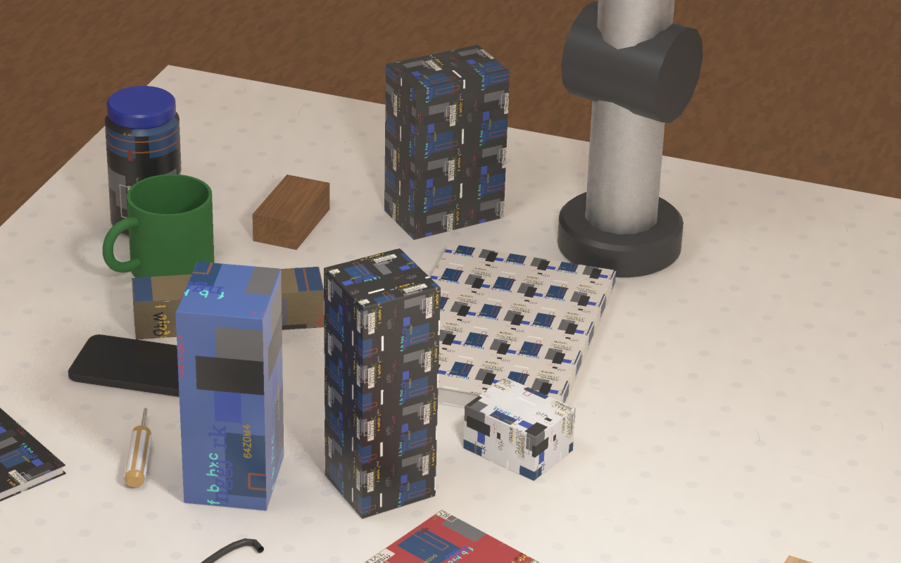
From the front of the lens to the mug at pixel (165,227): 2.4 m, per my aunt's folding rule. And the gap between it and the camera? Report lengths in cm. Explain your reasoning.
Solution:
Depth = 240.0 cm (given)
There's nothing to calculate: the depth is 240.0 cm.
